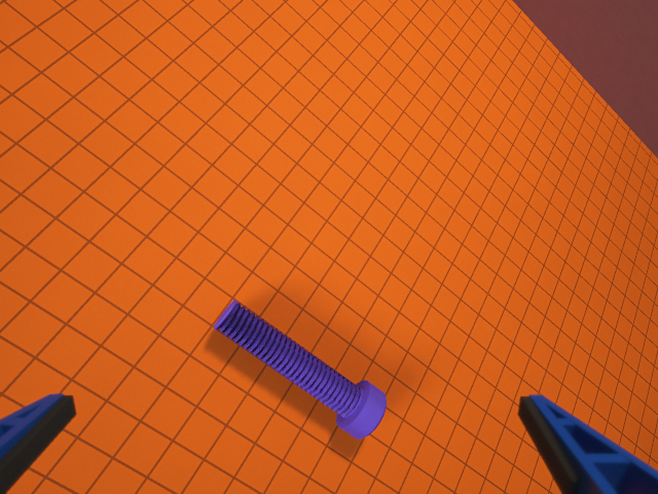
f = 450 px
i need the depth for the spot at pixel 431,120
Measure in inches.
~14.2 inches
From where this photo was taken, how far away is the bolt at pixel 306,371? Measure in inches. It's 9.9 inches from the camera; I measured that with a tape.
9.9 inches
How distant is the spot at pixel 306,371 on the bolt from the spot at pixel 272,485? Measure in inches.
~2.7 inches
